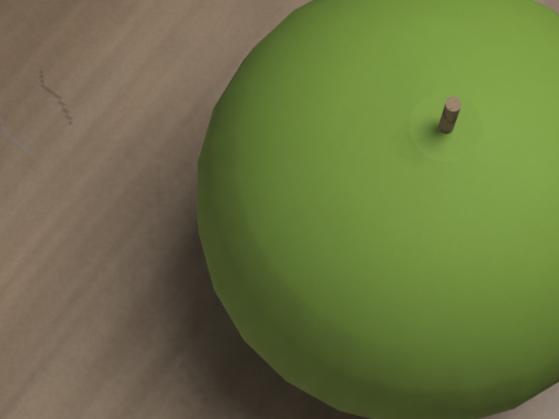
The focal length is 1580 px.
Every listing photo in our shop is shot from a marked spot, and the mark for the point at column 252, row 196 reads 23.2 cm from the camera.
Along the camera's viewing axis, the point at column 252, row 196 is 23.2 cm out.
